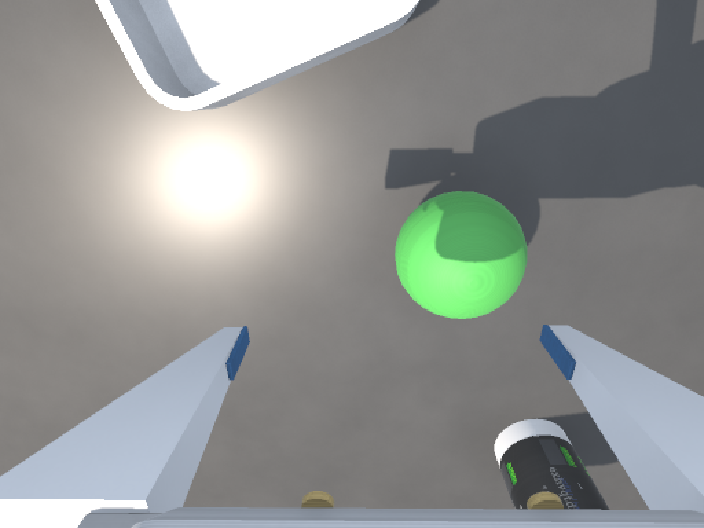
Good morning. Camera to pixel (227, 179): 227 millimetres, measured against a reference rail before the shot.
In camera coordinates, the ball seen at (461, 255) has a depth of 172 millimetres.
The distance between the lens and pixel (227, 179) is 227 millimetres.
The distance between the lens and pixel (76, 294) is 263 millimetres.
